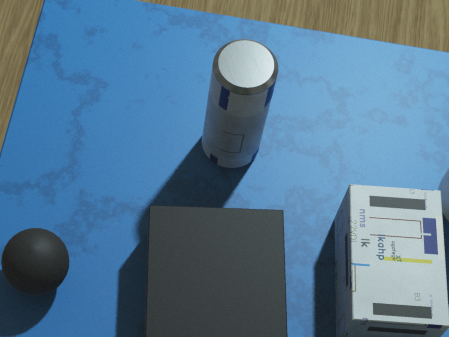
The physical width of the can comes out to 2 inches.
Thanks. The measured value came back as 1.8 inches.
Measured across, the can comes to 1.8 inches.
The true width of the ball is 1.9 inches.
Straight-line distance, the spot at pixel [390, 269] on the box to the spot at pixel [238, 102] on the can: 6.3 inches.
